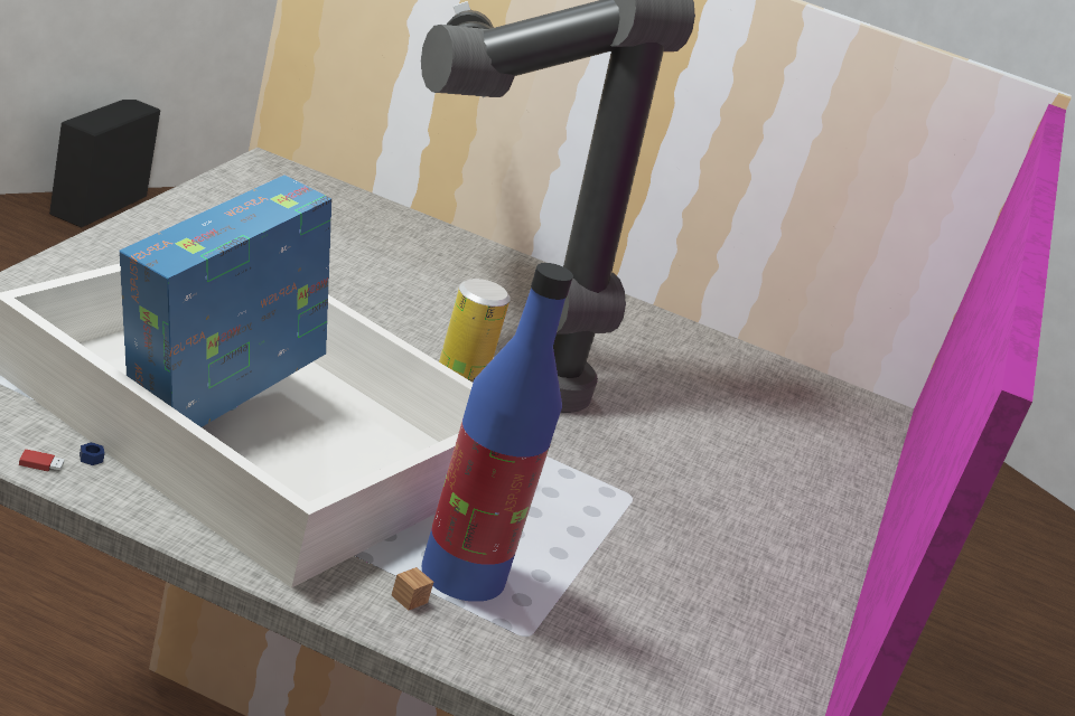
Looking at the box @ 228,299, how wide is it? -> 0.21 meters.
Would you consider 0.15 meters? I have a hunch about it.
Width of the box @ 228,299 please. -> 0.21 meters.
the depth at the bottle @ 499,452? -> 1.24 meters.
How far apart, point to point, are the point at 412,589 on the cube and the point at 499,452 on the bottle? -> 0.14 meters.
